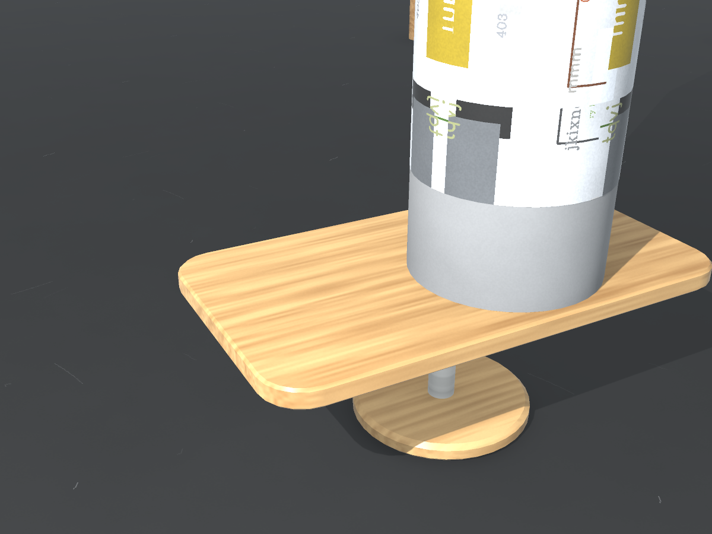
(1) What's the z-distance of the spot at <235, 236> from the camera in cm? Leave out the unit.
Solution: 52.3
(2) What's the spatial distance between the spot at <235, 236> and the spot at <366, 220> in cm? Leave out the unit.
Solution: 16.9
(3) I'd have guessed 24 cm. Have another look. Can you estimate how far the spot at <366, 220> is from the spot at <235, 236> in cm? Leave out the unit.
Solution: 16.9
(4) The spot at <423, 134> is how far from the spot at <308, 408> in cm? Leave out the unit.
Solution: 10.2
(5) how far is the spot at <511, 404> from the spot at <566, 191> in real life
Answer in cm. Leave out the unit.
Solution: 11
